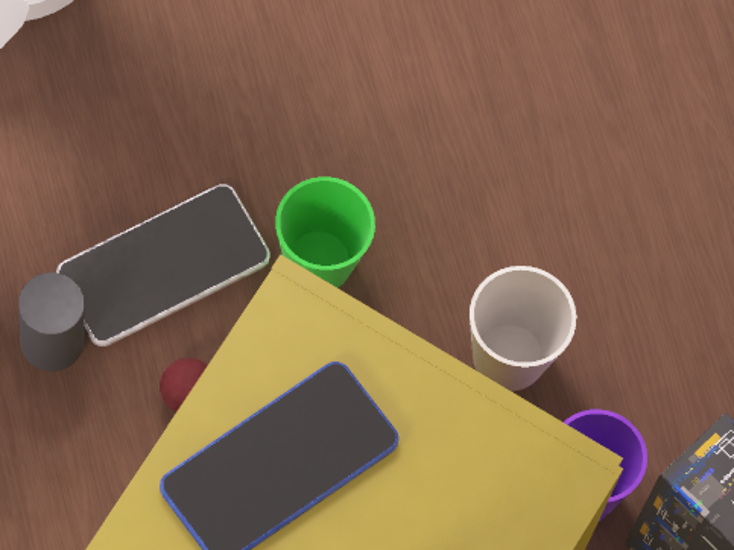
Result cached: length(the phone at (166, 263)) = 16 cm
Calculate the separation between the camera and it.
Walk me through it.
Actual size = 16.0 cm, as given
Endpoints: (85, 303), (251, 220)
Size in pixels = sqrt((251 - 85)**2 + (303 - 220)**2) = 186 px
Focal length ~ 3770 px
Depth = focal length * actual size / size in pixels = 3770 * 16.0 / 186 = 324.3 cm
